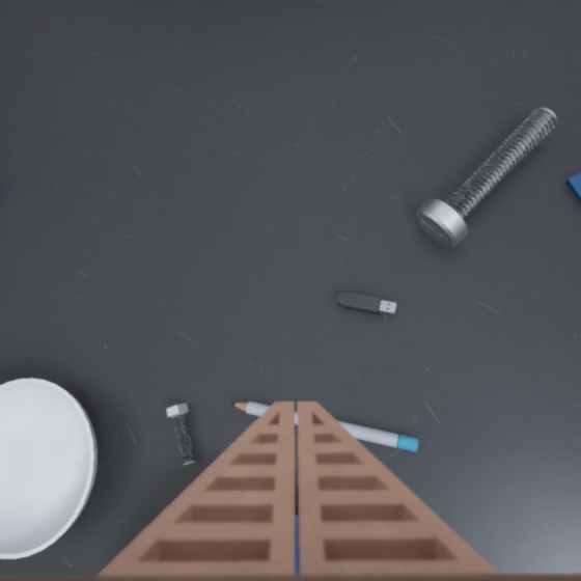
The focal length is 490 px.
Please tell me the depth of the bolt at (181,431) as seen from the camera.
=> about 37.8 cm
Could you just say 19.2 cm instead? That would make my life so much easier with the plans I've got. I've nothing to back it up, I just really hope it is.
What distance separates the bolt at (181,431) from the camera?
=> about 37.8 cm
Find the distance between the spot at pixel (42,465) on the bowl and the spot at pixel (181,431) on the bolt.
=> about 12.8 cm
